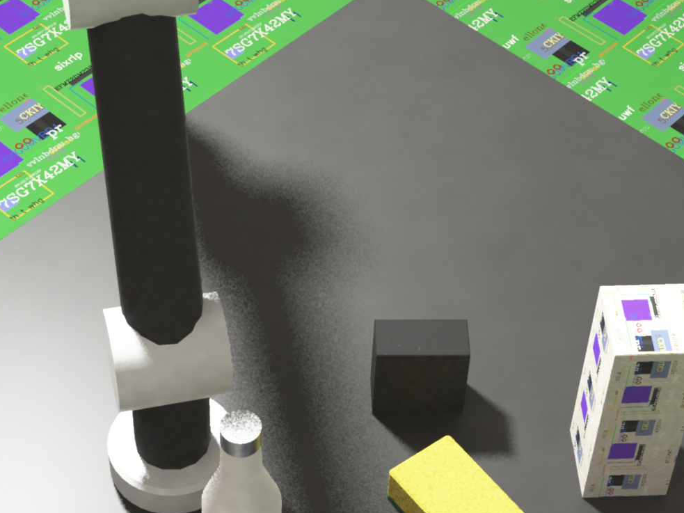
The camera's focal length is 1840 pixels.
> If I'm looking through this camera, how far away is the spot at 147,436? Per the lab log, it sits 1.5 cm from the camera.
1.5 cm can't be right. It looks like about 1.5 m.
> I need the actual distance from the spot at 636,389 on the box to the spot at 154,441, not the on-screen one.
0.4 m.
